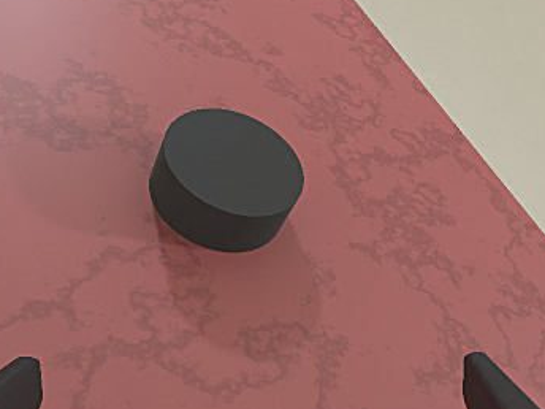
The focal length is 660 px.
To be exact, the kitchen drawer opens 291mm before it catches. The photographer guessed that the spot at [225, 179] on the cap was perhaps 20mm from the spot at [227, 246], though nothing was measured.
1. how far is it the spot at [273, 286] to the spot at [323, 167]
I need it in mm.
75mm.
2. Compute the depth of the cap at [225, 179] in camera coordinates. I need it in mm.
234mm.
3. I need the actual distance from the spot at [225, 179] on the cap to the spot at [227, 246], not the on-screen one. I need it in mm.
24mm.
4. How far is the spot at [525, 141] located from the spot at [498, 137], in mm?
122mm.
